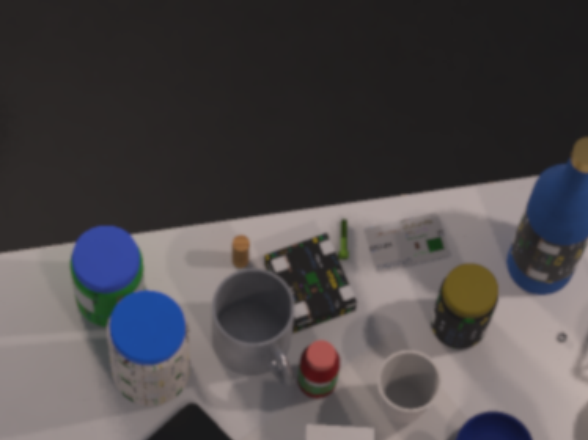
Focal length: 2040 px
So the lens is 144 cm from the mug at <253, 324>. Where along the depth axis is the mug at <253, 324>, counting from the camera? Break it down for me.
Depth ≈ 144.0 cm (given)
No estimate is needed, so the answer is 144.0 cm.
